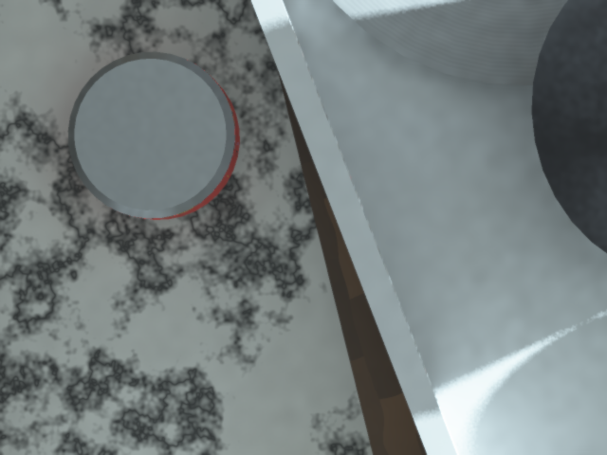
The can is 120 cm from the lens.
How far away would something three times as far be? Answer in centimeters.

360

